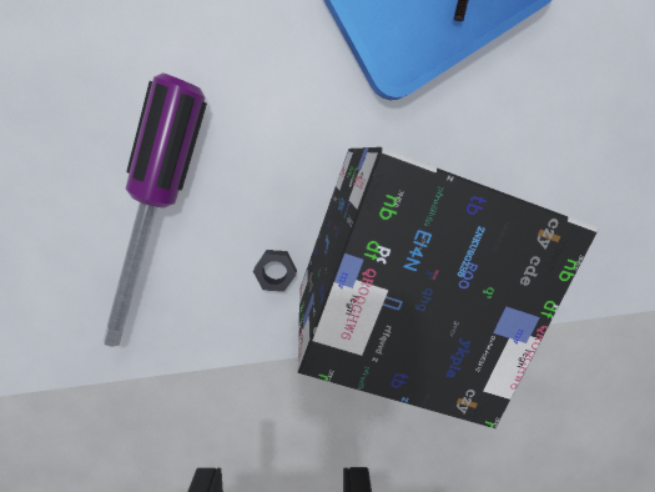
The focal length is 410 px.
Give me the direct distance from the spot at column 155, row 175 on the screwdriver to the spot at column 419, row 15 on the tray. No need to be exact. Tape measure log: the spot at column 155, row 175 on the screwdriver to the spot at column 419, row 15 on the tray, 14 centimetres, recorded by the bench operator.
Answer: It comes to 14 centimetres.
